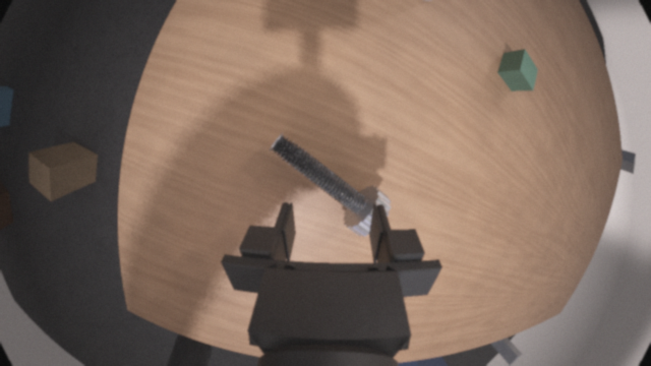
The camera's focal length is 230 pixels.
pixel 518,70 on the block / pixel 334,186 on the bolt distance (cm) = 22.6
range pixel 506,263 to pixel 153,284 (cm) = 49
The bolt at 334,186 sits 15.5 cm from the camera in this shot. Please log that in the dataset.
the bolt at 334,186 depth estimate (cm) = 15.5
